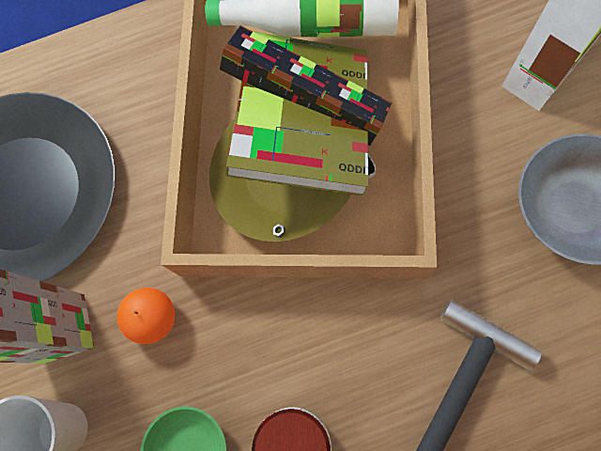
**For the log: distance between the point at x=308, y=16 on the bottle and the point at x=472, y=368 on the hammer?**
It's about 444 mm.

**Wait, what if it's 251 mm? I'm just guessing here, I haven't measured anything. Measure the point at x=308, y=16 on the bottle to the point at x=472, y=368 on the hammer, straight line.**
Approximately 444 mm.

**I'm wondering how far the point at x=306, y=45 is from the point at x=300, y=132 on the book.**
About 146 mm, straight-line.

